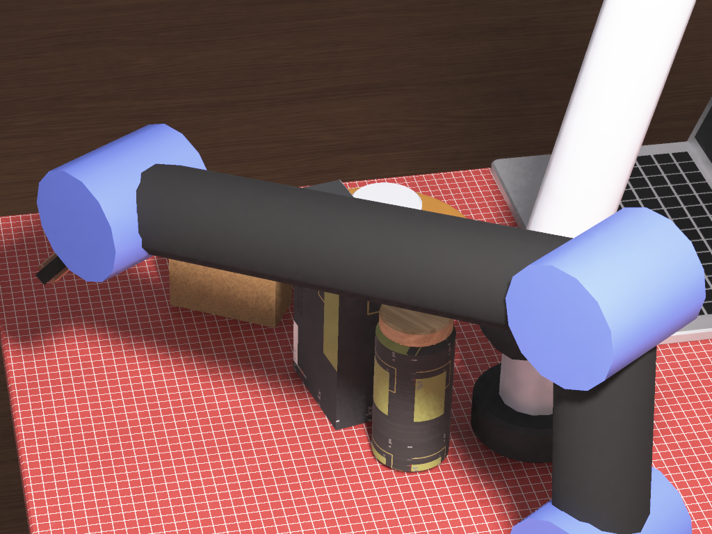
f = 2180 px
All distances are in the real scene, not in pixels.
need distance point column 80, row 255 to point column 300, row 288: 28 centimeters.
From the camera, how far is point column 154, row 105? 398 centimeters.
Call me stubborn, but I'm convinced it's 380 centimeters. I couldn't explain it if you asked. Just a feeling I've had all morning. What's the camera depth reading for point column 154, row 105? 398 centimeters.
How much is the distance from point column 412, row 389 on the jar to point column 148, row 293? 35 centimeters.
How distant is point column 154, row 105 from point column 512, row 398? 232 centimeters.
